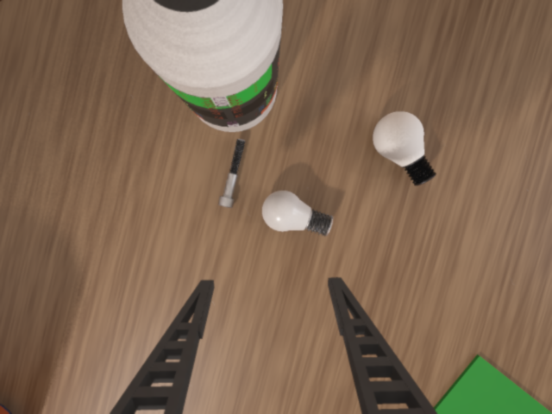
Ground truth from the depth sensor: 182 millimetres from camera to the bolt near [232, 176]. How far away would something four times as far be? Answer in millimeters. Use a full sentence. Going by the figure you gave, it's 728 millimetres.
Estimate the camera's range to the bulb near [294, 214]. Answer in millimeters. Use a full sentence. The camera is separated from the bulb near [294, 214] by 169 millimetres.
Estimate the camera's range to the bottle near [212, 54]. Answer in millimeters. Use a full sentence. The depth at the bottle near [212, 54] is 98 millimetres.
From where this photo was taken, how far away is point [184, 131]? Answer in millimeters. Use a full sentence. Relative to the camera, point [184, 131] sits at a depth of 187 millimetres.
